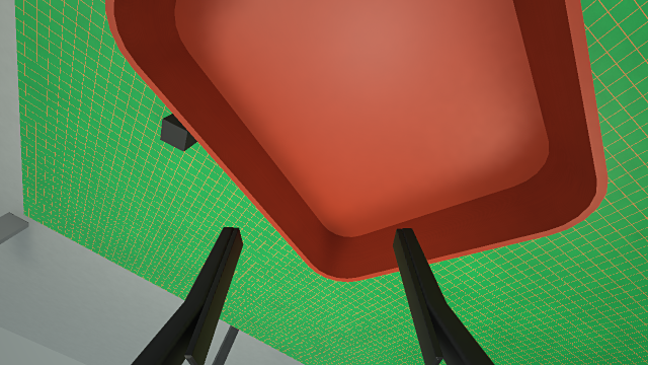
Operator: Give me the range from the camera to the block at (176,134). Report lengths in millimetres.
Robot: It's about 261 millimeters away.
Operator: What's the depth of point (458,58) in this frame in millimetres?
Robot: Its depth is about 202 millimeters.
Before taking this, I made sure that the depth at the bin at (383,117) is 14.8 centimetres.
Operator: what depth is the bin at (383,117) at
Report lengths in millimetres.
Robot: According to the information above, 148 millimeters.
